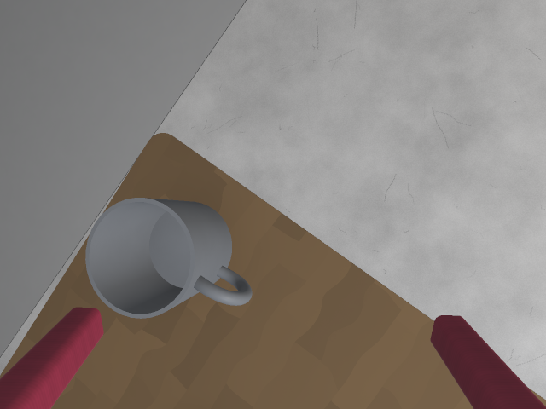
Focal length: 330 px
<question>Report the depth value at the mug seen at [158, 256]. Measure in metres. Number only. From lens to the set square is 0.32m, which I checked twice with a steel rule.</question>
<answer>0.31</answer>
